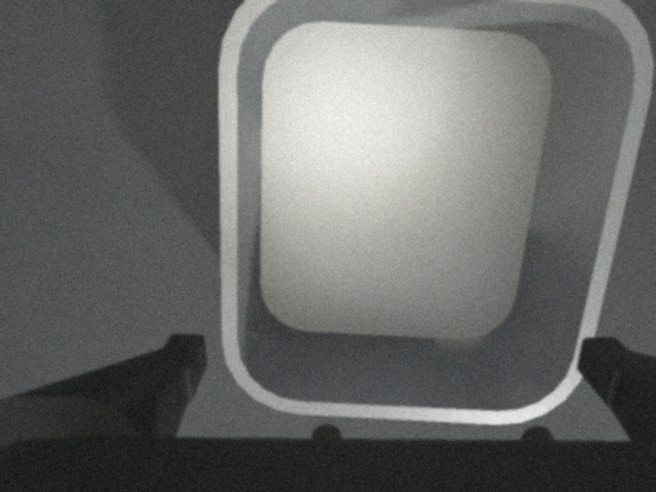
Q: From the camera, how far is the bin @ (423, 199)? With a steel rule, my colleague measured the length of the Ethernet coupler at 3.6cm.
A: Roughly 19.6cm.
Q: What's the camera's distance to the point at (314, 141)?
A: The camera is 18.9cm from the point at (314, 141).
